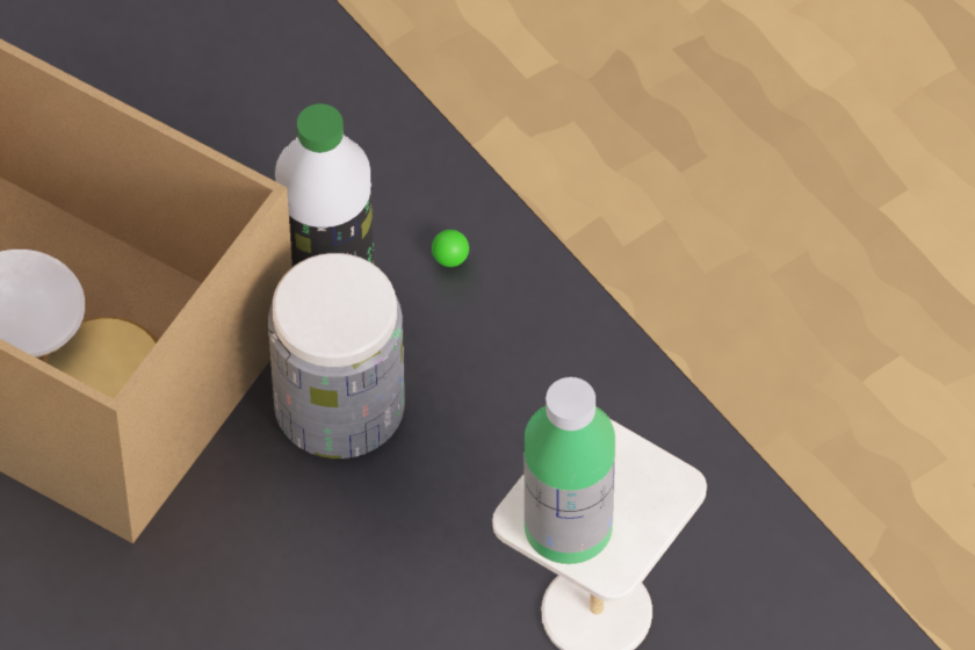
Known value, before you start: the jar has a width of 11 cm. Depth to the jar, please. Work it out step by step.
Physical span = 11.0 cm (as stated)
Edge pixels: (270, 358), (401, 353)
Span in pixels = √((401 - 270)² + (358 - 353)²) = 131 px
Focal length ≈ 5310 px
Distance = focal length · physical span / span in pixels = 5310 · 11.0 / 131 = 445.9 cm
